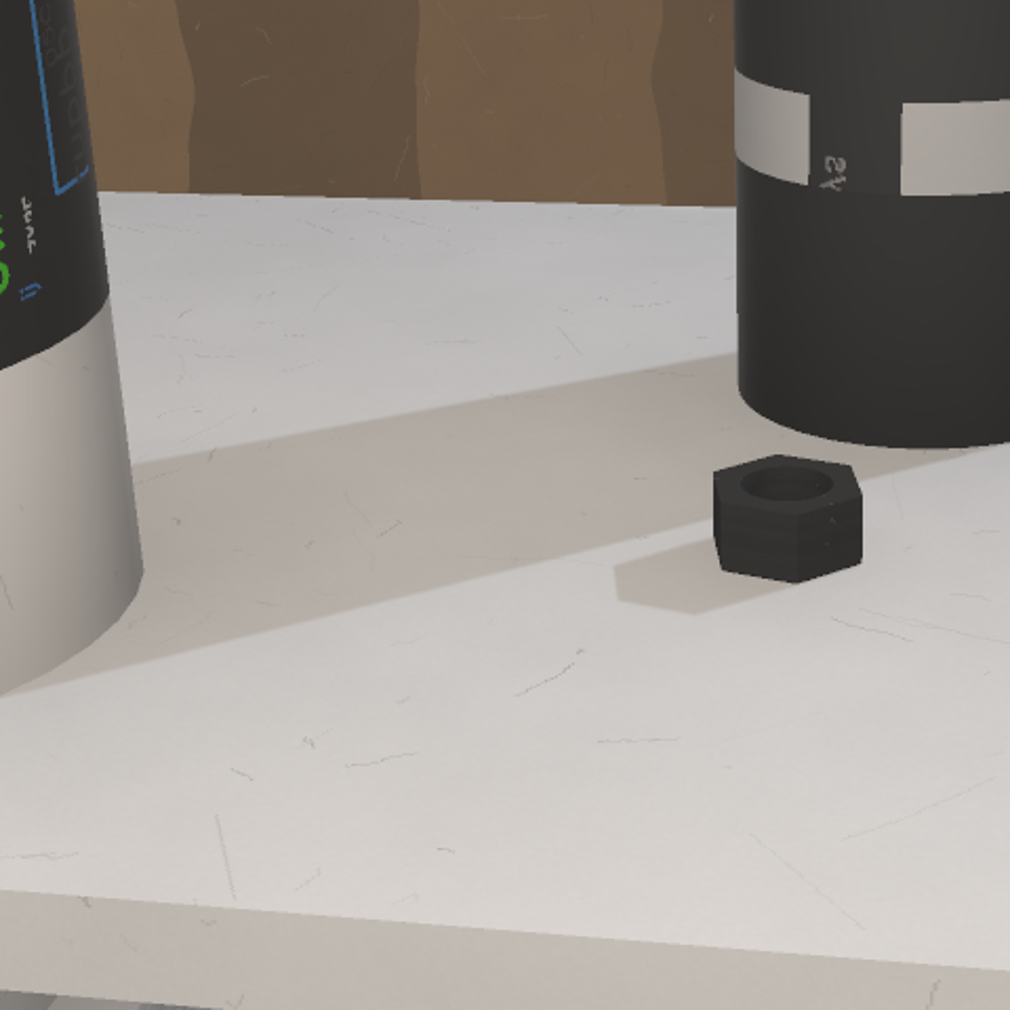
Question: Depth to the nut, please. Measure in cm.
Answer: About 29 cm.

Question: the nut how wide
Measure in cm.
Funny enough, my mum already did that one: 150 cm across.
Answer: Roughly 2 cm. The 150 cm figure must have the wrong number or unit.

